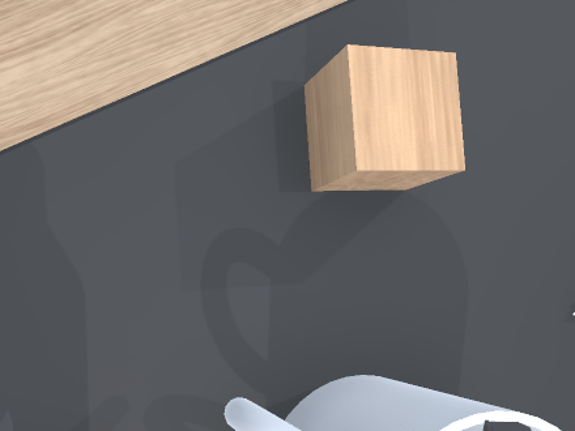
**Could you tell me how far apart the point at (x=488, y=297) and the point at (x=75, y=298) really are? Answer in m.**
approx 0.18 metres

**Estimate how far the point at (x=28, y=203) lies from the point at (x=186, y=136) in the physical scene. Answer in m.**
About 0.06 metres apart.

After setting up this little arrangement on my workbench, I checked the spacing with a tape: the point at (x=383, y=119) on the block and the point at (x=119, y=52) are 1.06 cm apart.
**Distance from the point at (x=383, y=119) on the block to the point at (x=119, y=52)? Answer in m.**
That 1.06 cm doesn't fit this picture. I'd estimate 1.06 metres.

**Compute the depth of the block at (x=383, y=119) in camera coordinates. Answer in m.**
Roughly 0.23 metres.

